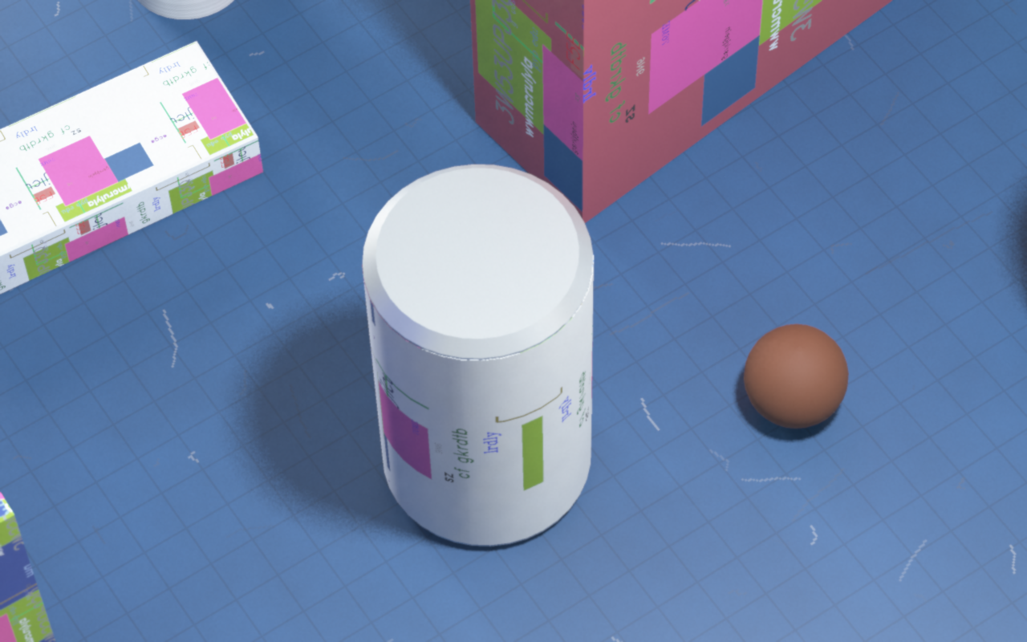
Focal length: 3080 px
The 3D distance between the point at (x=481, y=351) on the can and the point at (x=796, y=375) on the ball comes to 137 mm.
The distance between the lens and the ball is 961 mm.
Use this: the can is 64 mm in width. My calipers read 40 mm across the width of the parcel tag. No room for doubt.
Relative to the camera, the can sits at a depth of 858 mm.
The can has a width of 64 mm.
